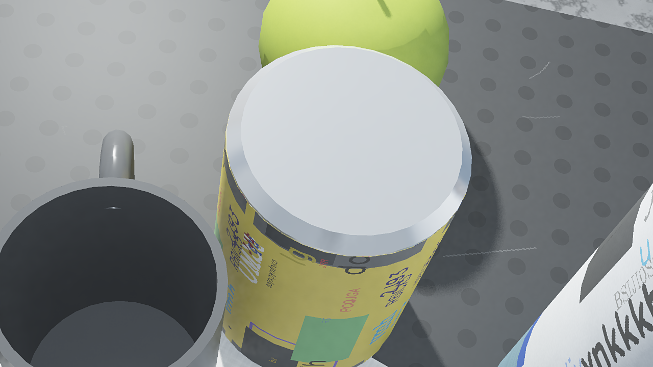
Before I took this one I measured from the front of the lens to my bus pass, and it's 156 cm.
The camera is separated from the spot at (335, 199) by 27 cm.
